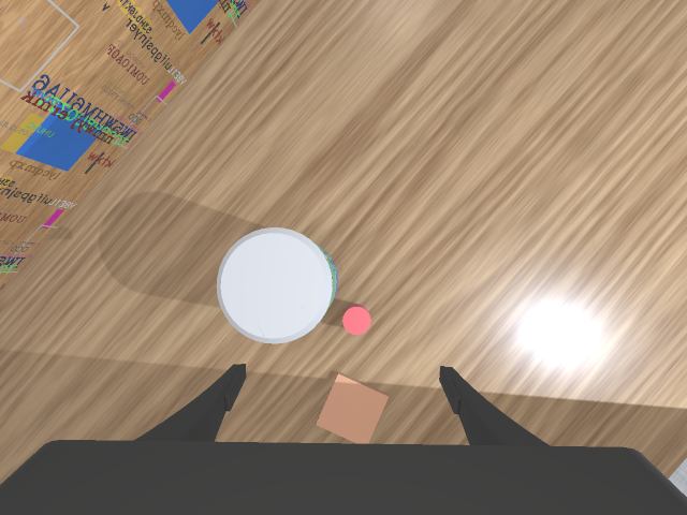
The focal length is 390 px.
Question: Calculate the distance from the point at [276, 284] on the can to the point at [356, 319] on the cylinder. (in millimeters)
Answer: 102 mm

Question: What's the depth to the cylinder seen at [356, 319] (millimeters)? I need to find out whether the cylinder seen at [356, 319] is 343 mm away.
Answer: 323 mm

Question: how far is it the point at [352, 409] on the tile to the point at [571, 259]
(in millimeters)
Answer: 237 mm

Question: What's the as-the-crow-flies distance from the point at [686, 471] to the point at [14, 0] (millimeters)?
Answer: 1593 mm

